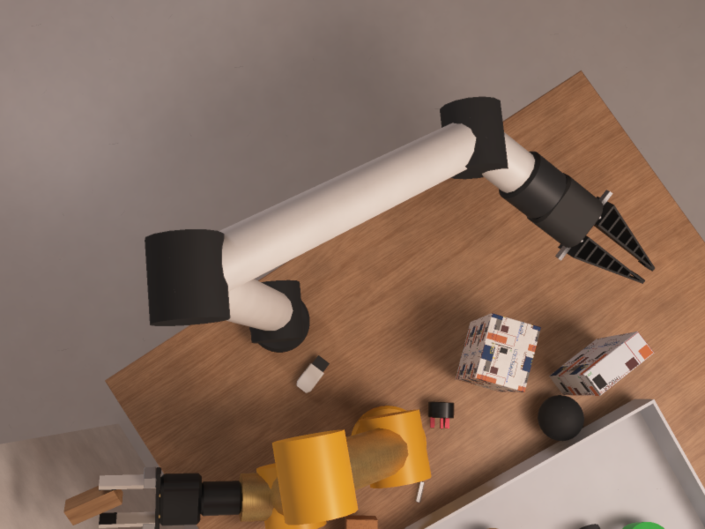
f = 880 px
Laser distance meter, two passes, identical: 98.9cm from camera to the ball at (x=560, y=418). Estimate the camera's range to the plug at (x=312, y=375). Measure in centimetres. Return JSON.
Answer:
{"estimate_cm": 102}
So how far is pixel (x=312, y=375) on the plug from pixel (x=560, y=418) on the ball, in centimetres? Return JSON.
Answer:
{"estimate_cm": 28.5}
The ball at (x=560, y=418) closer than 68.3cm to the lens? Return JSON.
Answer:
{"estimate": false}
